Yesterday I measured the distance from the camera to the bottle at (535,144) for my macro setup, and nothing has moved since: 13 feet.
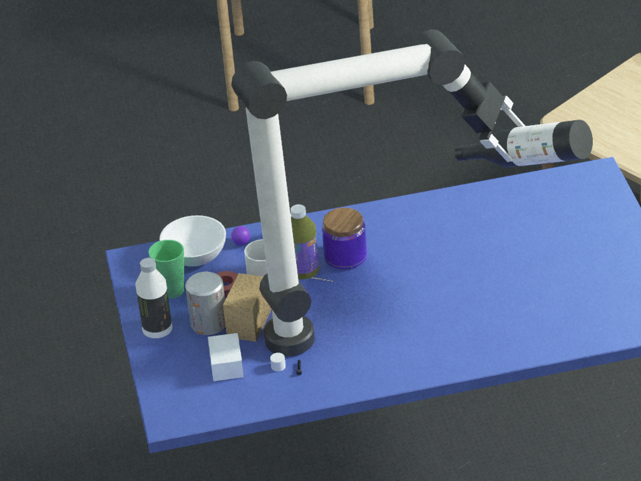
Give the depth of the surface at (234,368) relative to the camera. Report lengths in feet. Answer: The depth is 13 feet.
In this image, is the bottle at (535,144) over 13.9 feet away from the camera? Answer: no
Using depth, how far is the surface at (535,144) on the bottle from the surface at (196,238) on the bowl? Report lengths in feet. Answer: It comes to 2.3 feet.
